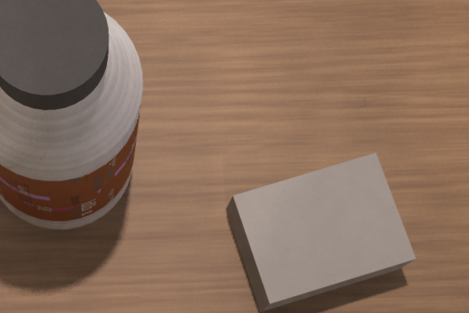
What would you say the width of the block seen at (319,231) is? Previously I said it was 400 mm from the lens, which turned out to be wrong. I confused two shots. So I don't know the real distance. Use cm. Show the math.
Distance ≈ 38.9 cm
Edges: (241, 255), (396, 207)
Size in the image = sqrt((396 - 241)^2 + (255 - 207)^2) = 162 px
Focal length ≈ 1220 px
Actual size = distance * size in the image / focal length = 38.9 * 162 / 1220 = 5.2 cm
